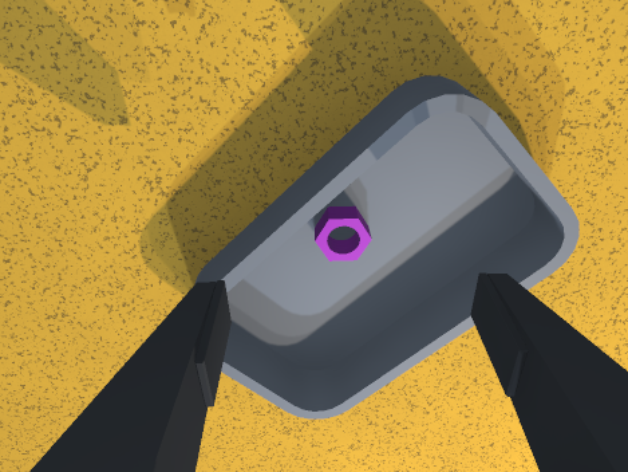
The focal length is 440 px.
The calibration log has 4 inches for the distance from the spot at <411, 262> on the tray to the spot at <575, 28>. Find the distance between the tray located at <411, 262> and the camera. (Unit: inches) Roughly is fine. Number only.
7

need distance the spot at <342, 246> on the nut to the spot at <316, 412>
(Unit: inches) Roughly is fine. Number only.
3

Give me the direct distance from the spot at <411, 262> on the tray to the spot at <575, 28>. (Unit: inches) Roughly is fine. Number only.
4

